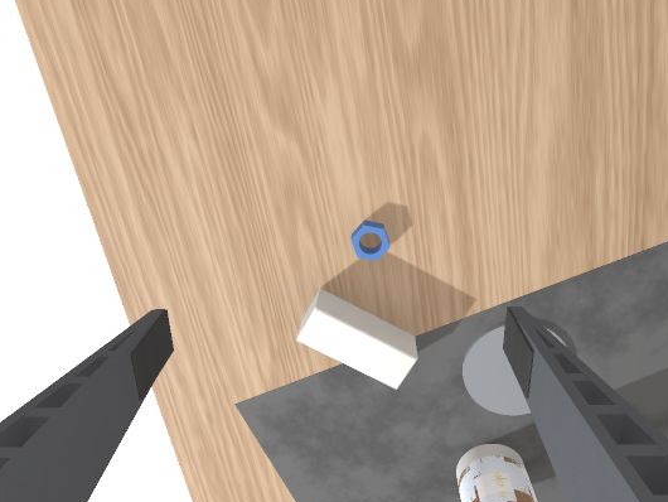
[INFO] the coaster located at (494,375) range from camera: 0.43 meters
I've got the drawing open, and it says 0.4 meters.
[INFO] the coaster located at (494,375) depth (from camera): 0.4 meters
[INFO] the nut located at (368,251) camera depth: 0.37 meters
